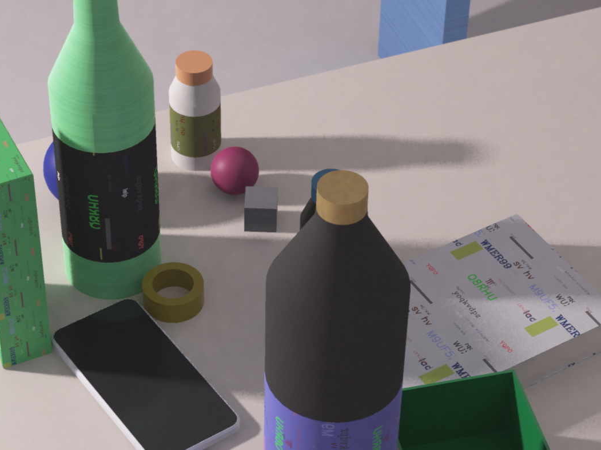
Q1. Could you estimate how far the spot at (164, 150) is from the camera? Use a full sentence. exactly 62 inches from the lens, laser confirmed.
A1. The range from the camera to the spot at (164, 150) is 62 inches.

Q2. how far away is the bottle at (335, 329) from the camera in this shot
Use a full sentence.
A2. Measured from the camera, the bottle at (335, 329) is 43.1 inches away.

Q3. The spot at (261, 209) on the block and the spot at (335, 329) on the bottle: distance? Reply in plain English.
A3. Straight-line distance, the spot at (261, 209) on the block to the spot at (335, 329) on the bottle: 15.8 inches.

